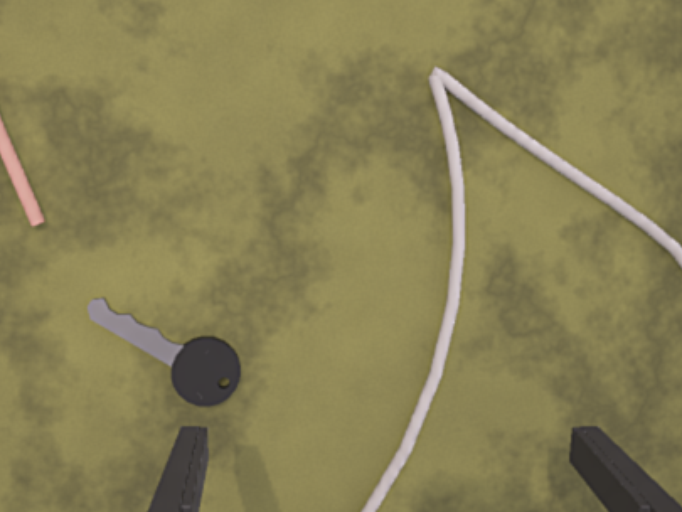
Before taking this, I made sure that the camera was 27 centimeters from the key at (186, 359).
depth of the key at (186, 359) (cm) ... 27
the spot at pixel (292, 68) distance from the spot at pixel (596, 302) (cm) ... 18
